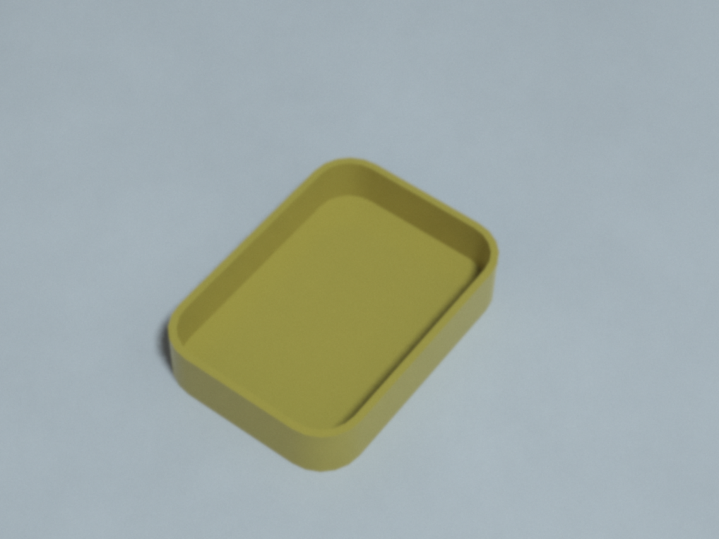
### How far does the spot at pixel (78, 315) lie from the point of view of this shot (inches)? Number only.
19.9

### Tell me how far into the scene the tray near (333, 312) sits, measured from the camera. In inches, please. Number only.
19.8

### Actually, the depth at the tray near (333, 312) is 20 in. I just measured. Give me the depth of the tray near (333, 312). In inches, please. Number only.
20

